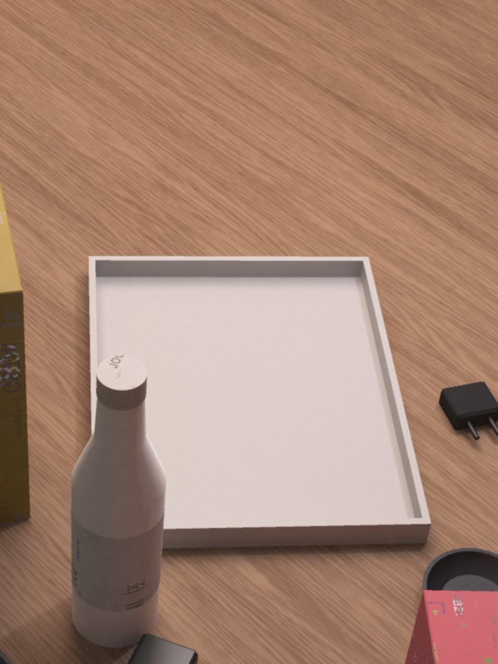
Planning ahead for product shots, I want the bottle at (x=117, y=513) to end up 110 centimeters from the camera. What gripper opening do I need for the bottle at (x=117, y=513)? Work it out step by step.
Depth ≈ 92.9 cm
Endpoints: (71, 501), (164, 501)
Apparent size = 164 - 71 = 93 px
Focal length ≈ 1480 px
True size = depth * apparent size / focal length = 92.9 * 93 / 1480 = 5.8 cm
